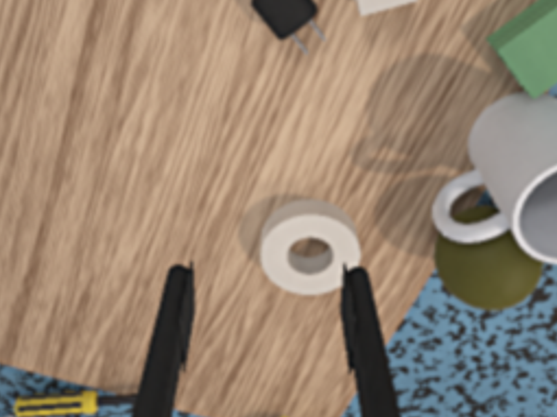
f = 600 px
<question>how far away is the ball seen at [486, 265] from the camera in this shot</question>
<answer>36.8 cm.</answer>
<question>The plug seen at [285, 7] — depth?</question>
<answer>31.4 cm.</answer>
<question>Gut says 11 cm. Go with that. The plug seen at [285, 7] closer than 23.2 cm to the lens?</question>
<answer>No.</answer>
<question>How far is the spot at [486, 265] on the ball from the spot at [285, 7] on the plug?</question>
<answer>19.3 cm.</answer>
